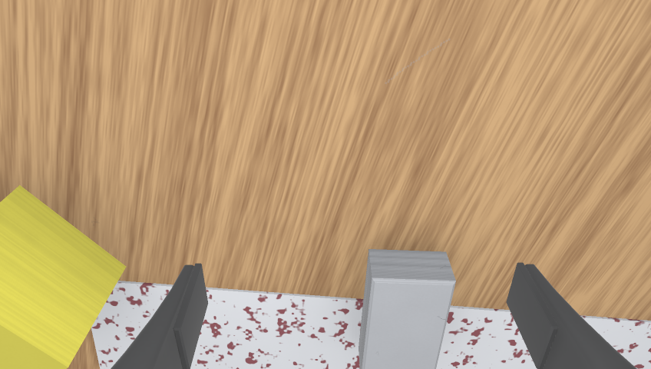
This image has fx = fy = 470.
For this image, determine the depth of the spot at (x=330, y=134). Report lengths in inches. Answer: 6.5 inches.
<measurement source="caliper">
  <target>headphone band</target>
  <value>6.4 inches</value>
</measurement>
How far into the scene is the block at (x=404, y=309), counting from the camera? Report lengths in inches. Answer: 7 inches.
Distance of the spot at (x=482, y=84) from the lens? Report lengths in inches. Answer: 6.2 inches.
